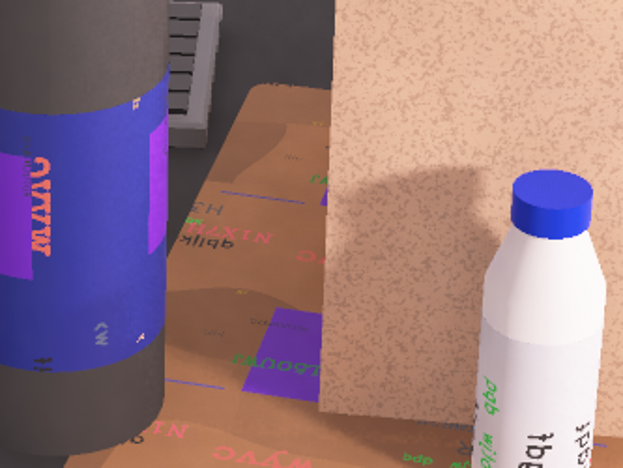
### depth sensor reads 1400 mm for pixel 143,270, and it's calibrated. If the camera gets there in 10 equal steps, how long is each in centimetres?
That would be 14 centimeters.

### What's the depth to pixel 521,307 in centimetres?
The camera is 134.6 centimeters from pixel 521,307.

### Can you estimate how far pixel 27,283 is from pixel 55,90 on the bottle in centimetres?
It comes to 9.8 centimeters.

